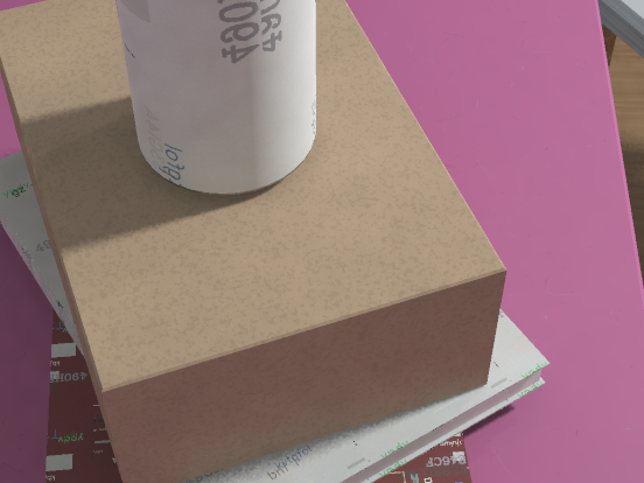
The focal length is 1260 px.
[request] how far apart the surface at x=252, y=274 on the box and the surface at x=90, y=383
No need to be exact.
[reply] About 11 cm
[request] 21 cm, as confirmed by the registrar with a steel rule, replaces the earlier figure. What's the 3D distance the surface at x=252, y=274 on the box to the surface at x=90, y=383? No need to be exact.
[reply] 21 cm
